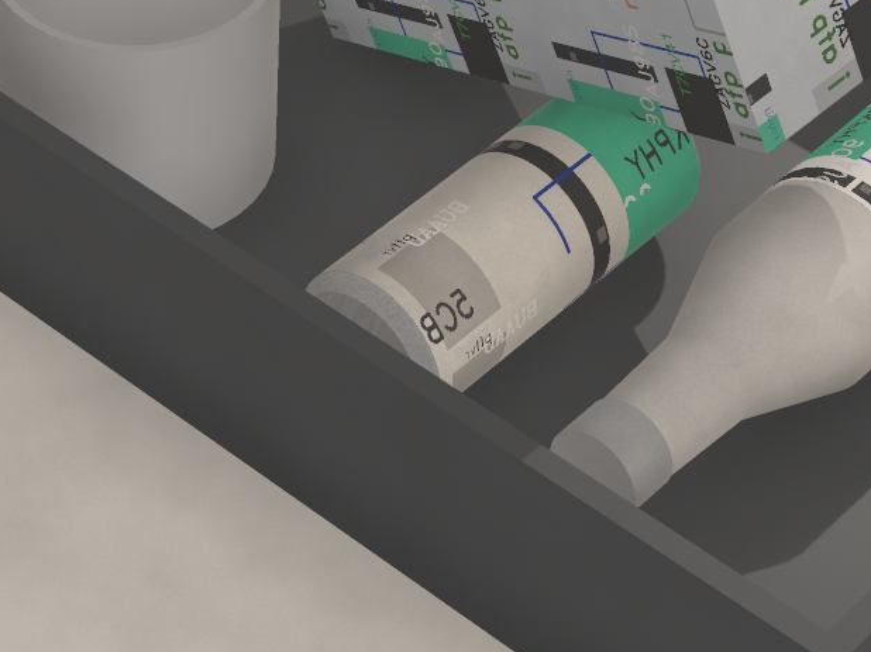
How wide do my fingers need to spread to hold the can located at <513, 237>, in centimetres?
5.1
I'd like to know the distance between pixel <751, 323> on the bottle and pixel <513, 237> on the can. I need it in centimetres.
7.4
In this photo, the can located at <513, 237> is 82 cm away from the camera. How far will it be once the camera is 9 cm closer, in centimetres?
73
